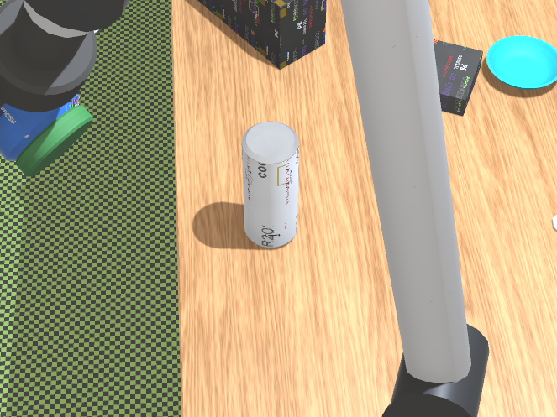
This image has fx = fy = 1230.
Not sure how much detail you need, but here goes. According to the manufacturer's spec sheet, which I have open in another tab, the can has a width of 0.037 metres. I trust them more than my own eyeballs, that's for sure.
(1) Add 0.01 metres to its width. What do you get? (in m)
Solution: 0.047 metres
